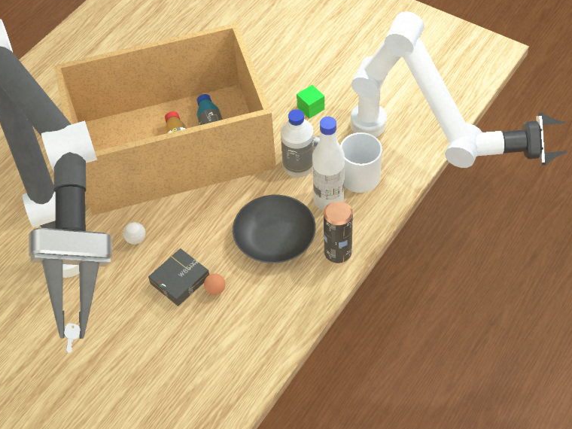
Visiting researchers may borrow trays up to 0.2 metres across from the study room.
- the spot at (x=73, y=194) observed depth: 1.4 metres
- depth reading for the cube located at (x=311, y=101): 2.01 metres
